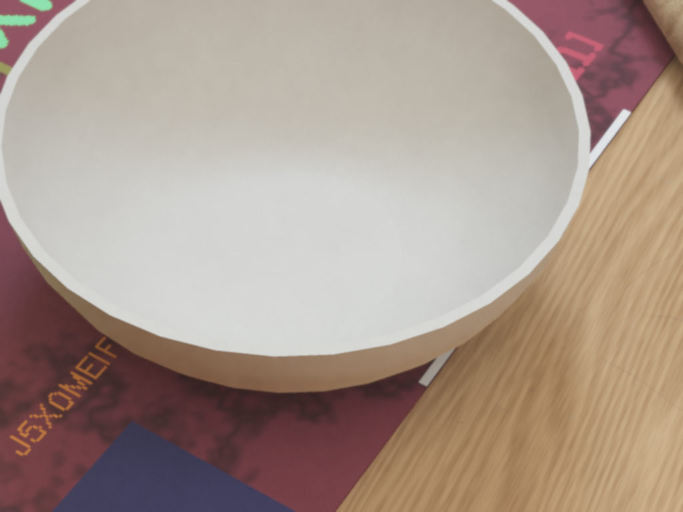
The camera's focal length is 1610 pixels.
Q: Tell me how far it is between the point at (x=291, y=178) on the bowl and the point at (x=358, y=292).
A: 50 millimetres
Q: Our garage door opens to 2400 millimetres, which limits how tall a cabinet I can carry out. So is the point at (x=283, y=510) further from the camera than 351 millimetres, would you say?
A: yes
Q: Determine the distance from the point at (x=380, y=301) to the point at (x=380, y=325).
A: 10 millimetres
